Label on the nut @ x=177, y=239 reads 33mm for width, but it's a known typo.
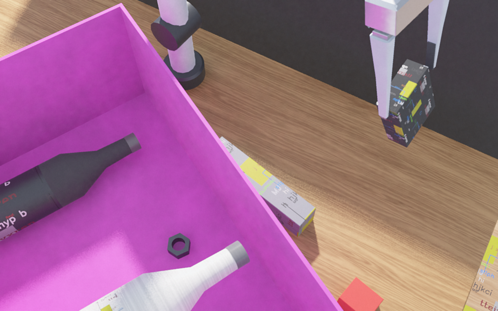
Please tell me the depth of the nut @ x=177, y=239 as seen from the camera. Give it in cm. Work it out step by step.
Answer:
True size ~ 3.6 cm
Edges: (168, 250), (190, 241)
Size in the image = sqrt((190 - 168)**2 + (250 - 241)**2) = 24 px
Focal length ~ 560 px
Distance from the camera = focal length * true size / size in the image = 560 * 3.6 / 24 = 84.0 cm
